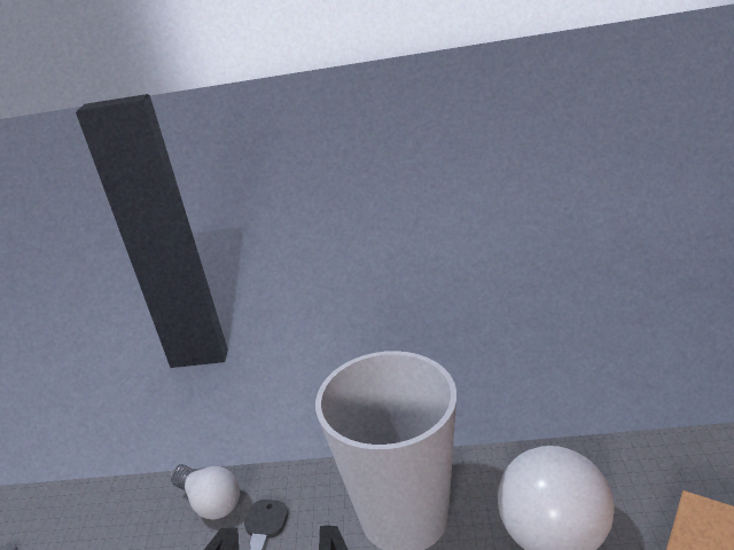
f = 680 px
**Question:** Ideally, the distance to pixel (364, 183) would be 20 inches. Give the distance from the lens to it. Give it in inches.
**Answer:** 114 inches.

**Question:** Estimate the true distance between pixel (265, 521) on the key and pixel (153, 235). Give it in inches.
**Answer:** 58 inches.

